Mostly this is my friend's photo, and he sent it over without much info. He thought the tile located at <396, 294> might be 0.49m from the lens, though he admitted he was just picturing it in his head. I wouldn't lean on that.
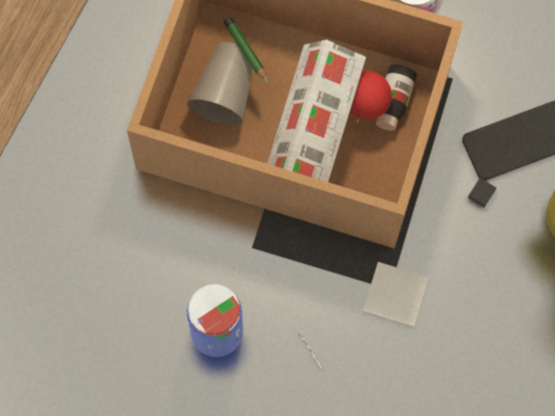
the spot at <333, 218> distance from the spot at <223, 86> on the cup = 0.25m
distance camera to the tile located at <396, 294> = 2.38m
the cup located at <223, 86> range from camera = 2.38m
